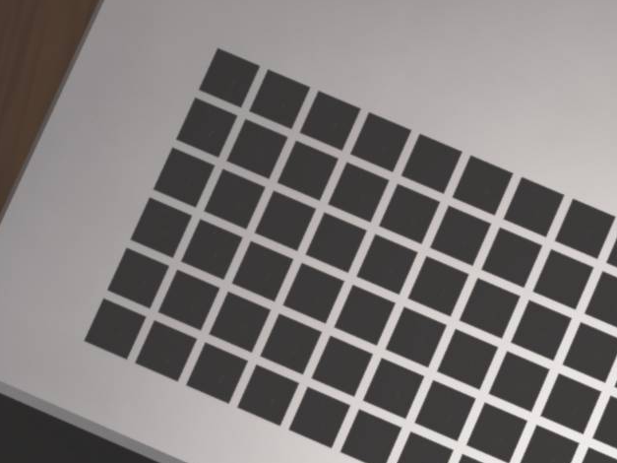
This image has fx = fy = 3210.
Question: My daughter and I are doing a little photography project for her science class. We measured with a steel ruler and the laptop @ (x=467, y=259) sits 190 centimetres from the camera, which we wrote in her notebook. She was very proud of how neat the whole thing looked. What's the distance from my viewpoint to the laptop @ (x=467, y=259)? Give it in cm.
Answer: 190 centimetres.

